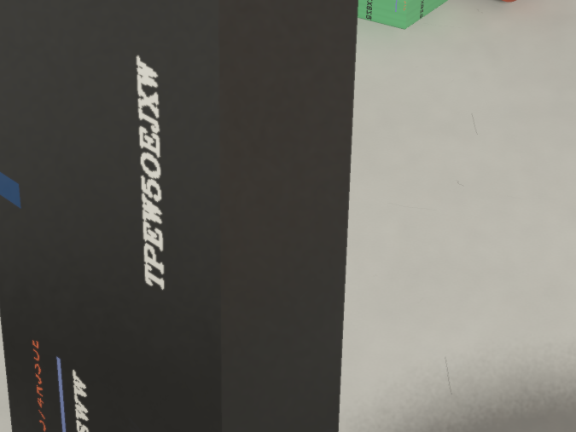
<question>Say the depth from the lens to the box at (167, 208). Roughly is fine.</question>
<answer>0.3 m</answer>
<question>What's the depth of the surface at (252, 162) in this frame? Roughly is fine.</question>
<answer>0.28 m</answer>
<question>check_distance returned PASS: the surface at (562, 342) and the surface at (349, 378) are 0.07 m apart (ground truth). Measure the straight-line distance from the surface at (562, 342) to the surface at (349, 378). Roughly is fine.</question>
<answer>0.07 m</answer>
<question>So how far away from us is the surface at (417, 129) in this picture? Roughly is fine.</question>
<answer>0.57 m</answer>
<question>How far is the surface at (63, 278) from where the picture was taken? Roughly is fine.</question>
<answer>0.33 m</answer>
